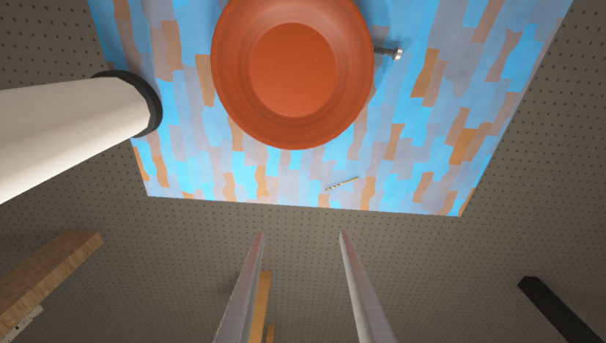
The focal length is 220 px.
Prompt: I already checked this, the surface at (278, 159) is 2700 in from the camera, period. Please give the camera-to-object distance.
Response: About 14 in, going by the photo. Is 2700 in a typo?

